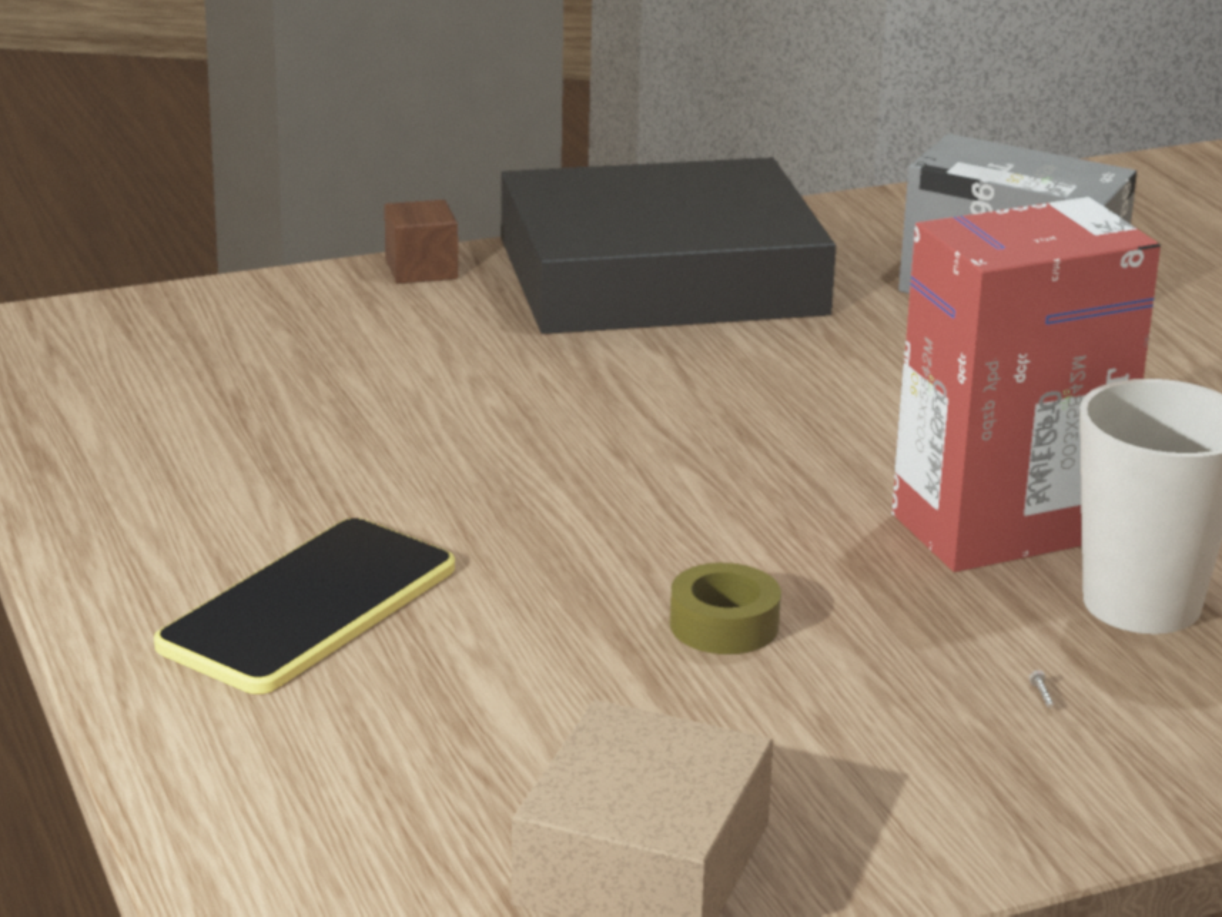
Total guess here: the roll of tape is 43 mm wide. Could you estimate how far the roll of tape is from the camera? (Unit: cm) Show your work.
Actual size ≈ 4.9 cm
Edge pixels: (670, 608), (779, 608)
Size in the image = 779 − 670 = 109 px
Focal length ≈ 2550 px
Distance from the camera = focal length × actual size ÷ size in the image = 2550 × 4.9 ÷ 109 = 114.6 cm
